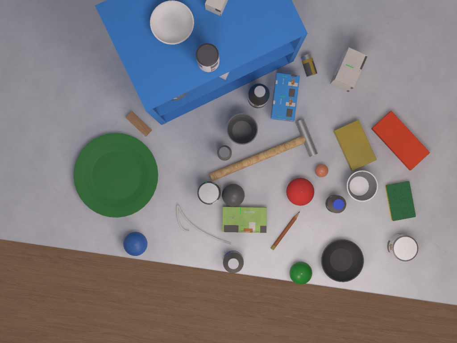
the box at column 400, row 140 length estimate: 17 cm.
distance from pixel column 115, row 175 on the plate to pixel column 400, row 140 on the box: 84 cm.
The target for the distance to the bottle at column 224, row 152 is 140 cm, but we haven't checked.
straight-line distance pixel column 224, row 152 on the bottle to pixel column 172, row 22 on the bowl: 59 cm.
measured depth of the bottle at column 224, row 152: 314 cm.
